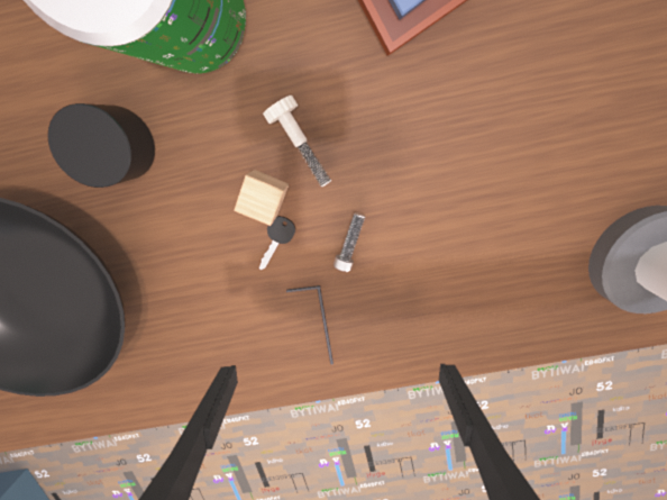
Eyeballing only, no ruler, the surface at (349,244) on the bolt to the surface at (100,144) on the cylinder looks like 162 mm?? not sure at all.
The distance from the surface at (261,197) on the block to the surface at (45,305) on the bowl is 231 mm.
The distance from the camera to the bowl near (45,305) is 320 mm.
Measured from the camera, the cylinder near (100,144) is 239 mm away.
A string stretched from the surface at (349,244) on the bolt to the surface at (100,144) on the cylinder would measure 187 mm.
